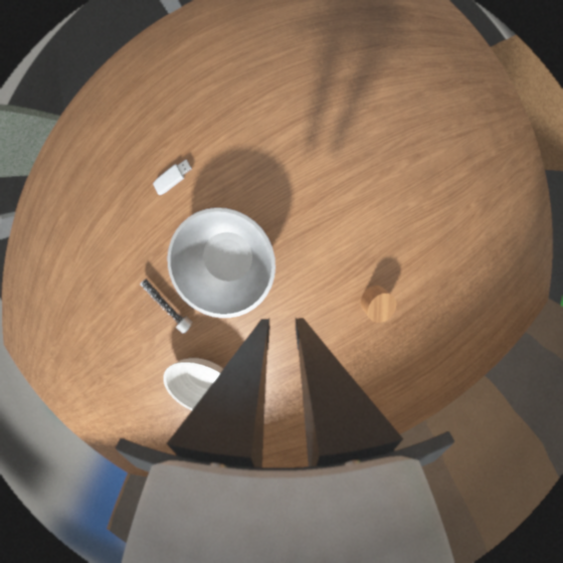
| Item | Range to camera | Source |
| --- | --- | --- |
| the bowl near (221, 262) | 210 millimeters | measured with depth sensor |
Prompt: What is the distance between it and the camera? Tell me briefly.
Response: 210 millimeters from the camera.

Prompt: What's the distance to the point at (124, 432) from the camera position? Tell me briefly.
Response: That's 362 millimeters.

